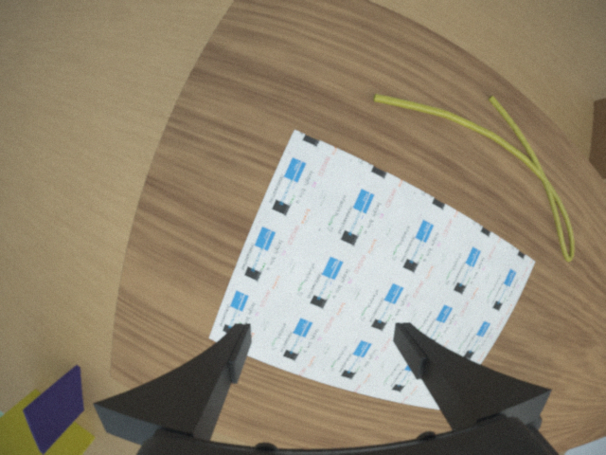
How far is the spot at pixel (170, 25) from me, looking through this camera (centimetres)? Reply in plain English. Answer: About 102.1 centimetres.
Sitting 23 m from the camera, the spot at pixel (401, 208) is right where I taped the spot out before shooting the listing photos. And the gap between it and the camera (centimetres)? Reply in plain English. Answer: It looks closer to 22.6 centimetres, so I'd double-check that 23 m.
